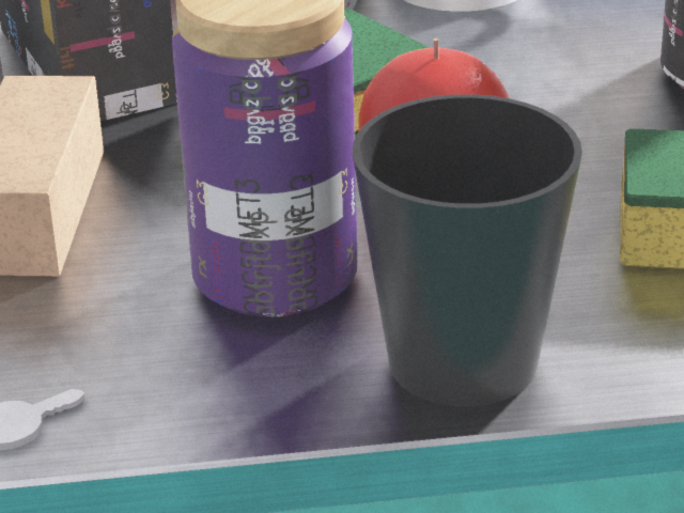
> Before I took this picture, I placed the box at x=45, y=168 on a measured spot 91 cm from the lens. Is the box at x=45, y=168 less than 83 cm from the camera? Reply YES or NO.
NO
